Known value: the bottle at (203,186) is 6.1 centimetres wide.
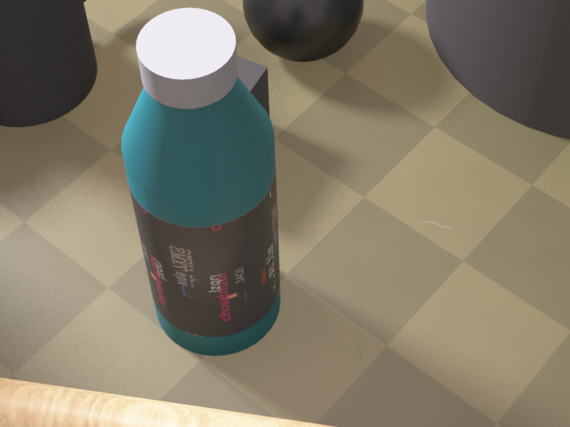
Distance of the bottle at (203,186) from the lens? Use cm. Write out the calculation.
Physical span = 6.1 cm, as given
Opposite edges: (131, 196), (275, 167)
Span in the image = √((275 - 131)² + (196 - 167)²) = 147 px
Focal length ≈ 1100 px
Depth = focal length × physical span / span in the image = 1100 × 6.1 / 147 = 45.6 cm
